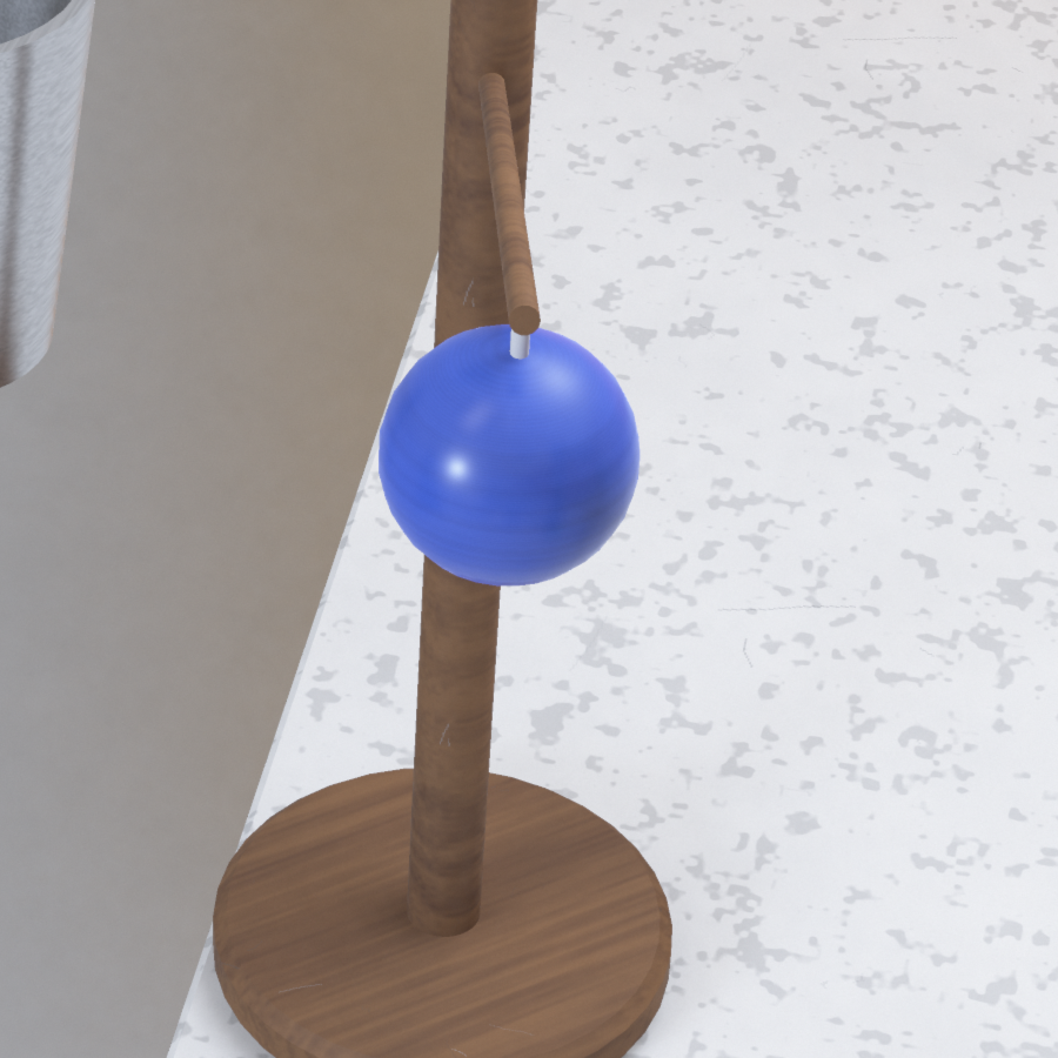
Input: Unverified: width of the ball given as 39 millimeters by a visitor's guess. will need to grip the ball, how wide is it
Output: about 42 millimeters
